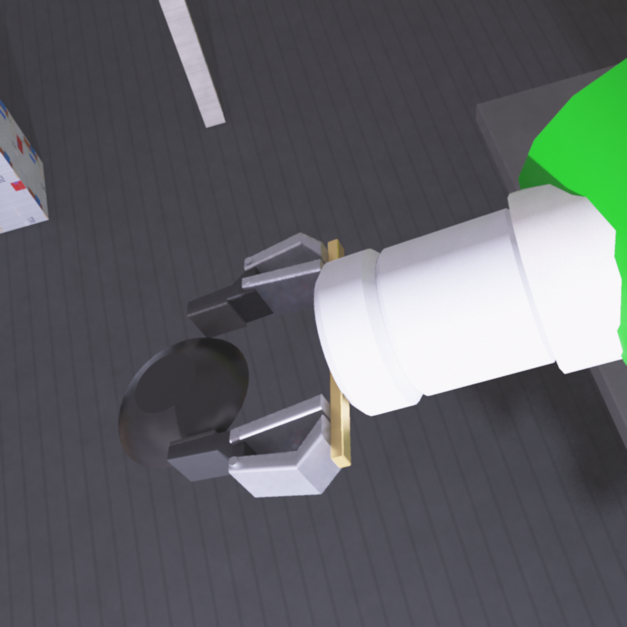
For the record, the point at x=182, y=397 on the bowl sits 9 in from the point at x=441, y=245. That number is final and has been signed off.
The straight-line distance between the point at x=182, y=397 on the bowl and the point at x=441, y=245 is 9 in.
